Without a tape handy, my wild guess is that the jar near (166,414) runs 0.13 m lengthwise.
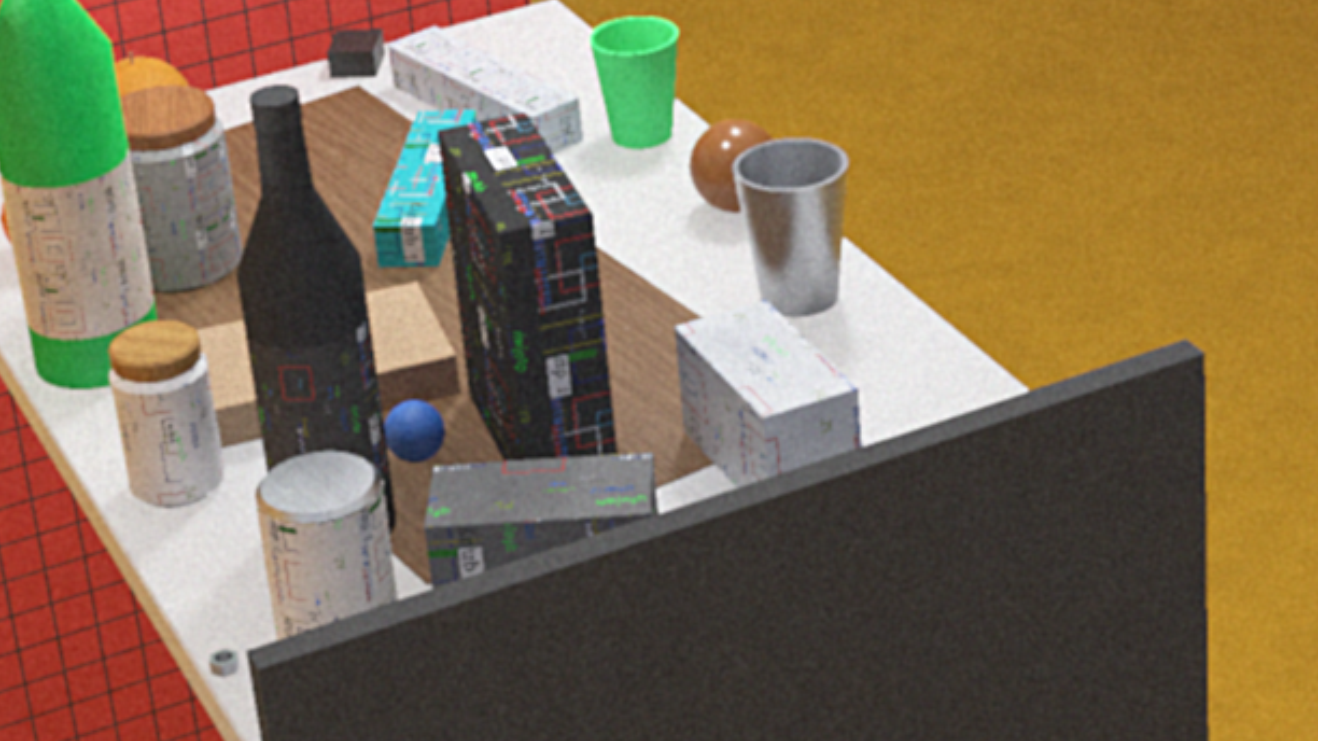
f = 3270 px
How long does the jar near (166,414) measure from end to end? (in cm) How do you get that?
Distance ~ 207.7 cm
Endpoints: (150, 324), (181, 504)
Size in pixels = sqrt((181 - 150)**2 + (504 - 324)**2) = 183 px
Real size = distance * size in pixels / focal length = 207.7 * 183 / 3270 = 11.6 cm
